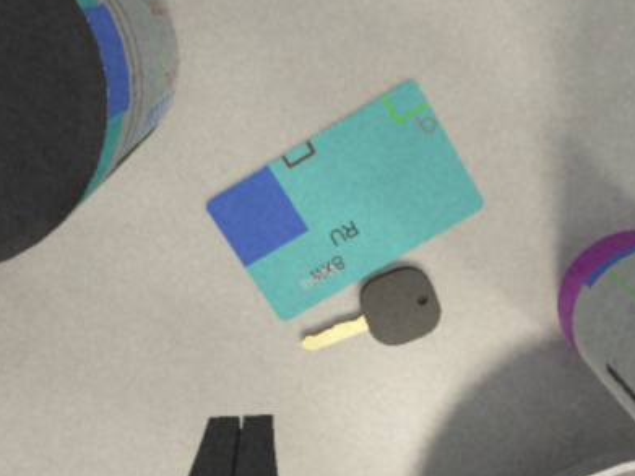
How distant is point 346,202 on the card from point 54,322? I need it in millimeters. 116
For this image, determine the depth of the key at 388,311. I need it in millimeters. 268
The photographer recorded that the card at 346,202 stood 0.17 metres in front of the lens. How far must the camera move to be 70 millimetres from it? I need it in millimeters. 100
